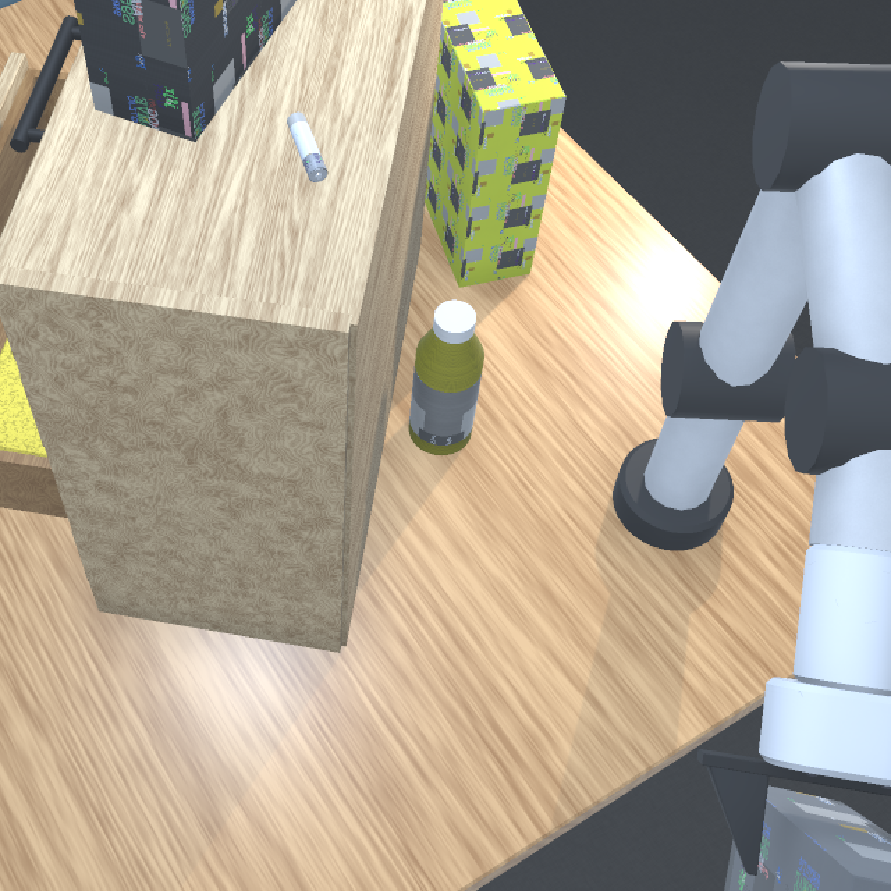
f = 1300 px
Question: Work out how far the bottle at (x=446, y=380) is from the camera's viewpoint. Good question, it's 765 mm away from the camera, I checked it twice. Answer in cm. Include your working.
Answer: Depth = 76.5 cm (given)
No estimate is needed, so the answer is 76.5 cm.
